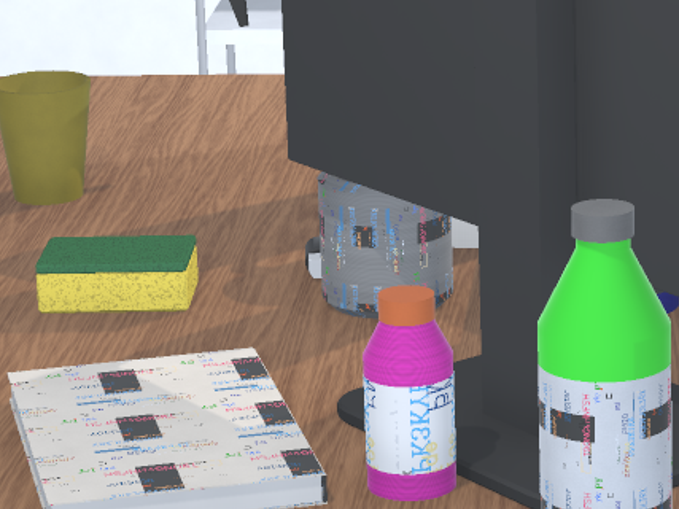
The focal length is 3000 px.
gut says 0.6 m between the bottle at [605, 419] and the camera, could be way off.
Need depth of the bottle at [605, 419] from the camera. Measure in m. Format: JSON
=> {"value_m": 1.43}
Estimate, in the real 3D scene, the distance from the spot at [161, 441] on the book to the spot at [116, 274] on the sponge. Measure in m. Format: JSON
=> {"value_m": 0.29}
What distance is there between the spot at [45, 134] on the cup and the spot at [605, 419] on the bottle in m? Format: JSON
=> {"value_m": 0.81}
